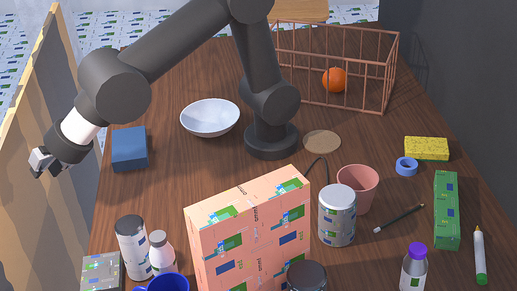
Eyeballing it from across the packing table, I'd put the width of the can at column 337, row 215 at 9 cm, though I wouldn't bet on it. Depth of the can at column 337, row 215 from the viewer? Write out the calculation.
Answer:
Actual size: about 7.1 cm
Opposite edges: (318, 215), (356, 215)
Size in the image = 356 - 318 = 38 px
Focal length: about 570 px
Distance = focal length * actual size / size in the image = 570 * 7.1 / 38 = 106.5 cm
